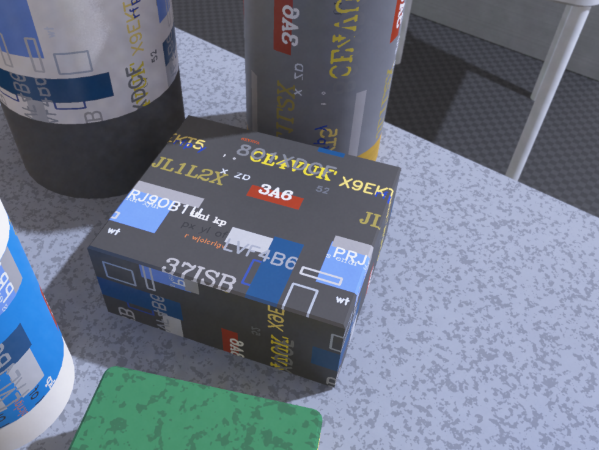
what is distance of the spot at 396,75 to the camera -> Approximately 65.5 inches
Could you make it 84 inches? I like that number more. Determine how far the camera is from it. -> Approximately 65.5 inches
